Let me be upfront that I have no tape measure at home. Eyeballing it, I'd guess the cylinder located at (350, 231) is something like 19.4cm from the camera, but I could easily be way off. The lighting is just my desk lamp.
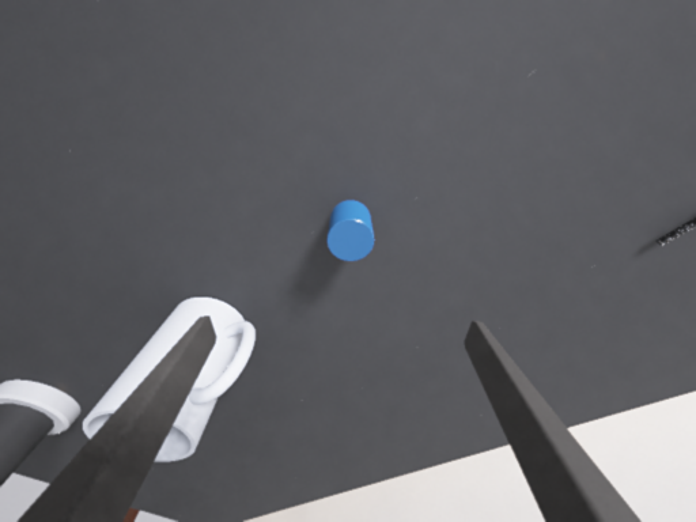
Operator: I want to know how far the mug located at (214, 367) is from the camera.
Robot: 20.5cm
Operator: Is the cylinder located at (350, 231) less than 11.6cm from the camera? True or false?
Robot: false
